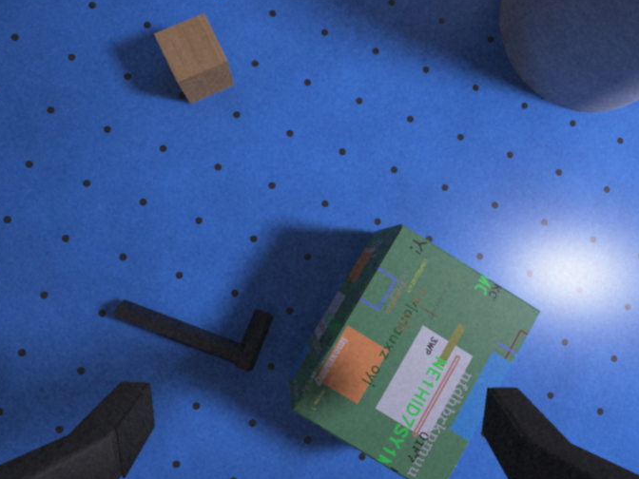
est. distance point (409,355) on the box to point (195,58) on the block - 14 centimeters
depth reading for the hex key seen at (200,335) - 16 centimeters
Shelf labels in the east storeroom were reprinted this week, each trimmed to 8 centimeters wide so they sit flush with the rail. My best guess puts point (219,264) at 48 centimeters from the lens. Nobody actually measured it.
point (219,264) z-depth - 17 centimeters
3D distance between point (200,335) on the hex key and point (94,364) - 5 centimeters
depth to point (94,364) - 16 centimeters
